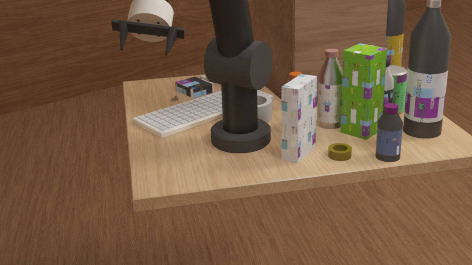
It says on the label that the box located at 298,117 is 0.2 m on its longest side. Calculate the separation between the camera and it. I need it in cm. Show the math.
Real span = 20.0 cm (given)
Edges: (297, 163), (299, 75)
Span in the image = √((299 - 297)² + (163 - 75)²) = 88 px
Focal length ≈ 610 px
Distance from the camera = focal length × real span / span in the image = 610 × 20.0 / 88 = 138.6 cm
